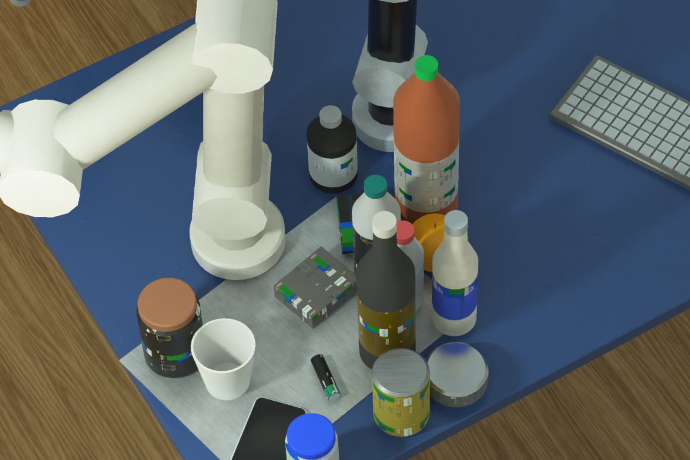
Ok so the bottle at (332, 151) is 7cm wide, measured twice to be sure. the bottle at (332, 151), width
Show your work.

Actual size: about 7.0 cm (as stated)
There's nothing to calculate: the width is 7.0 cm.
